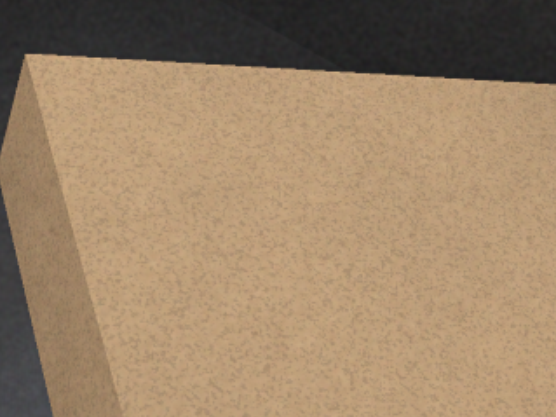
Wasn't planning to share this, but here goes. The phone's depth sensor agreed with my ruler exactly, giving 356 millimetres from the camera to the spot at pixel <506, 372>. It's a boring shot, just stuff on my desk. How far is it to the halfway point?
178 millimetres.

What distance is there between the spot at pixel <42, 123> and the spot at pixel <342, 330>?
108 millimetres.

